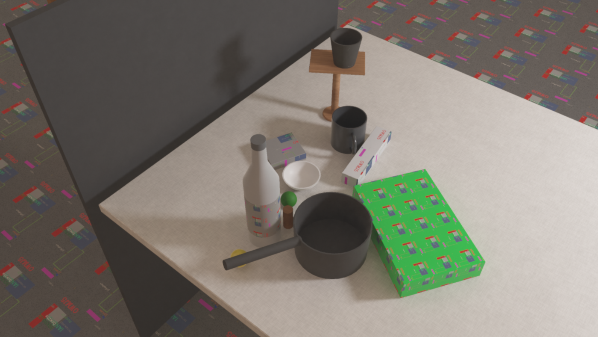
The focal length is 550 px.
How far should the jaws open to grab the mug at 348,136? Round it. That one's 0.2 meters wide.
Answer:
0.2 meters
